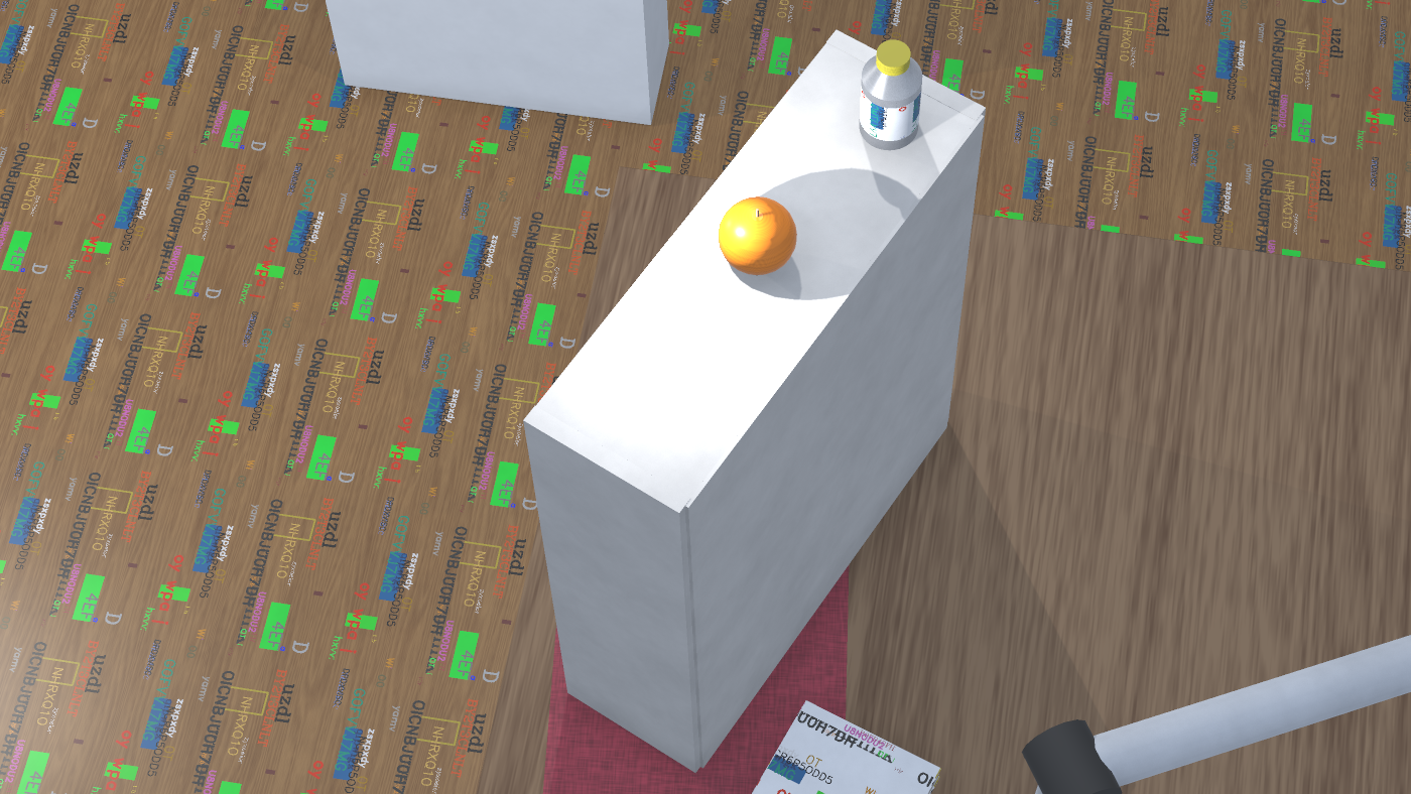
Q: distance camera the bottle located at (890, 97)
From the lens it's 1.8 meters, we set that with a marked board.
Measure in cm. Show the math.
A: Distance ~ 180.0 cm (from the question)
So the depth is 180.0 cm.
